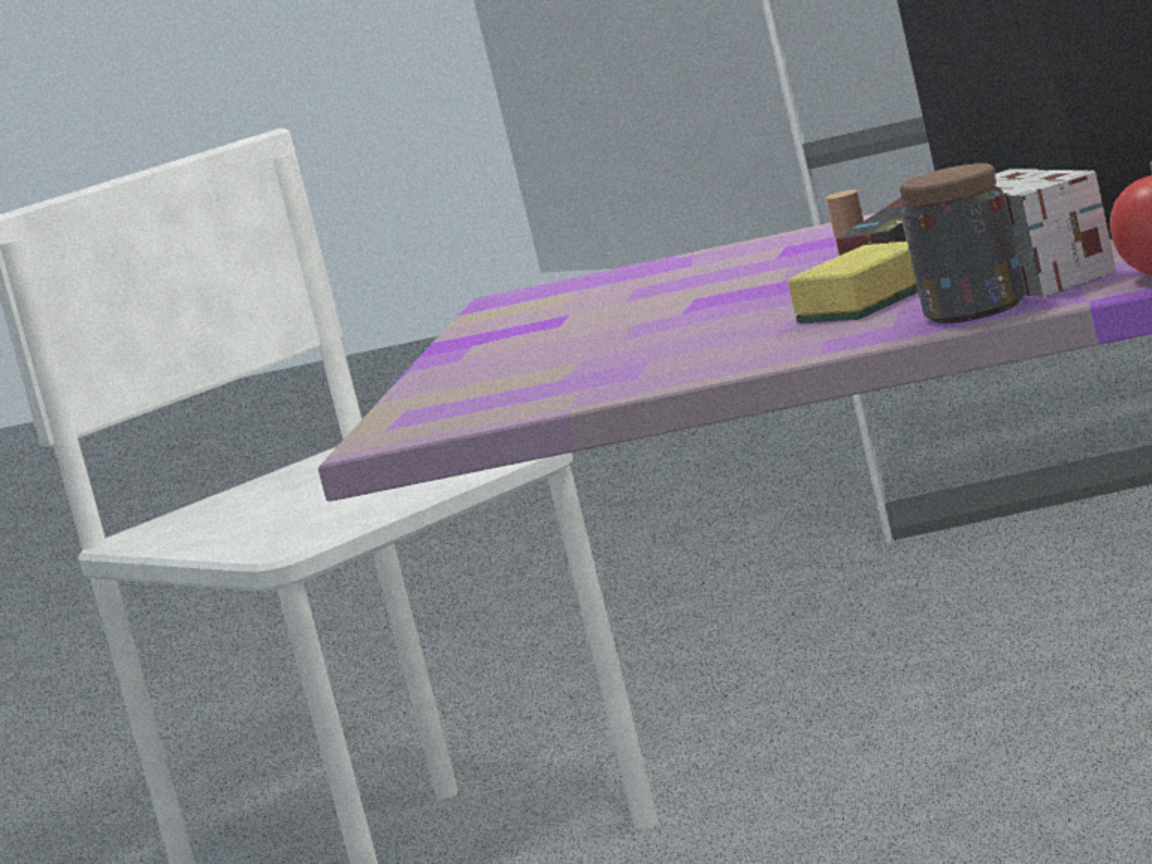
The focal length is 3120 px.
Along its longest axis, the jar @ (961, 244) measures 0.11 m.
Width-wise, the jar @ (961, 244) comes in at 0.07 m.
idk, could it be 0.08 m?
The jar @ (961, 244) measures 0.07 m across.
